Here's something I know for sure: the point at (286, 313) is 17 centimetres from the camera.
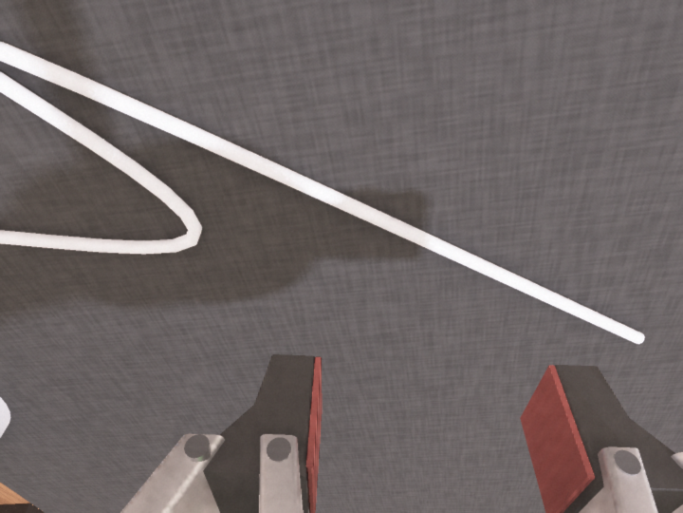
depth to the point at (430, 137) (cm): 12
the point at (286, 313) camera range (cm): 17
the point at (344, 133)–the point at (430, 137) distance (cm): 2
